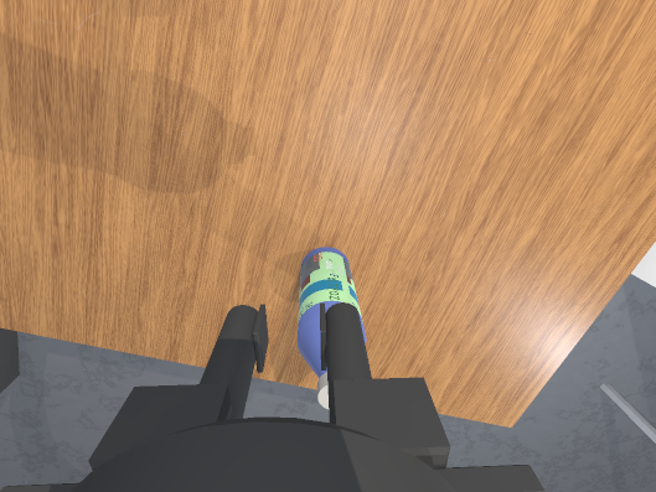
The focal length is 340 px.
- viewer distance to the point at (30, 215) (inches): 15.8
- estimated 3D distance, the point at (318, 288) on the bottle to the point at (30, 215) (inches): 14.1
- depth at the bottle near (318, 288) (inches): 13.8
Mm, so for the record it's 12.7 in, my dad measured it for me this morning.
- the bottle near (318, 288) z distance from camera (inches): 12.7
